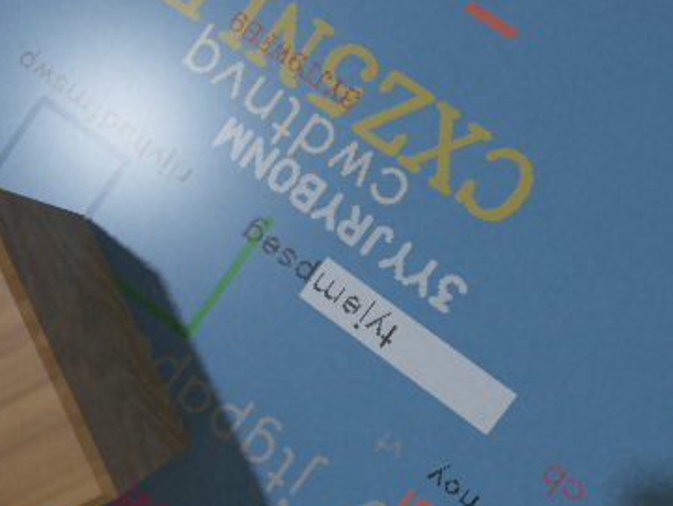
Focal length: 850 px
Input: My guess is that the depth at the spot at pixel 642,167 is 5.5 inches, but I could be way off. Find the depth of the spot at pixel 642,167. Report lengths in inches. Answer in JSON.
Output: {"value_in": 5.7}
